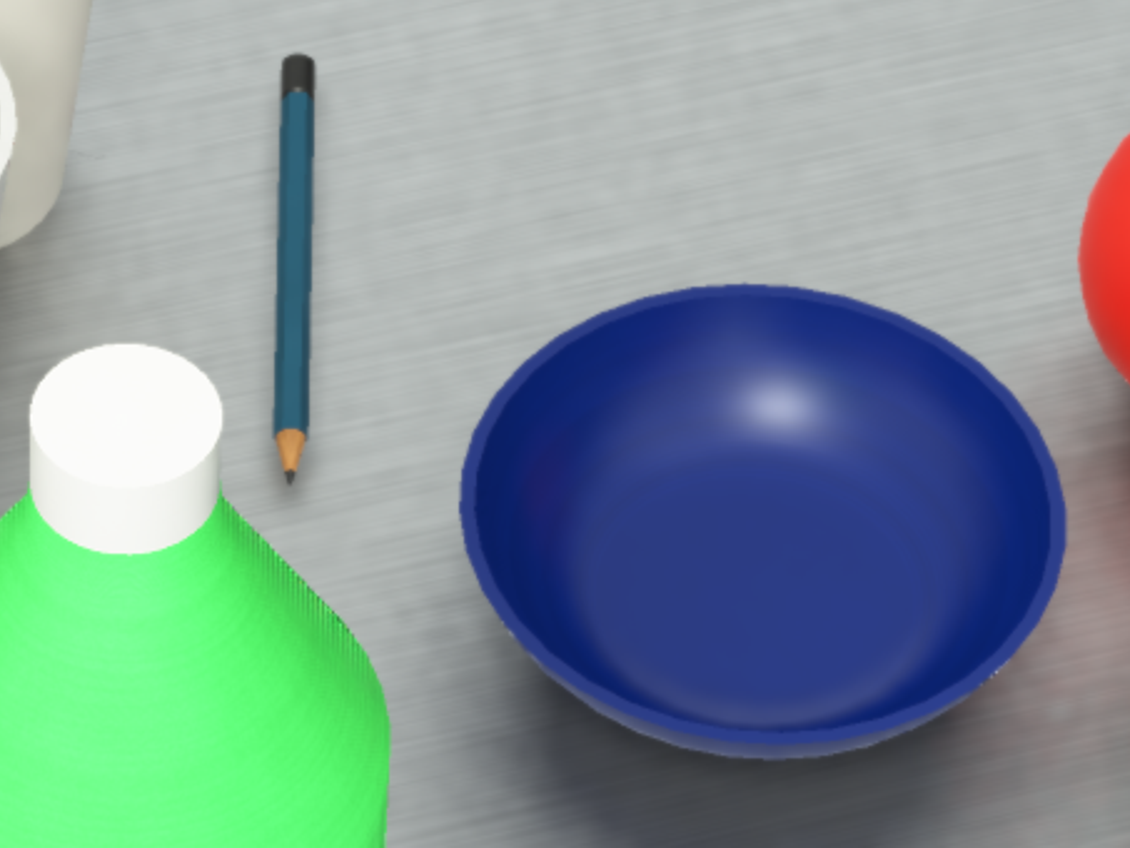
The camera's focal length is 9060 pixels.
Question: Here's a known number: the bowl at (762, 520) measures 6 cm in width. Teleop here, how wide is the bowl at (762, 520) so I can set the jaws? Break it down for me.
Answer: Real size = 6.0 cm (from the question)
There's nothing to calculate: the width is 6.0 cm.
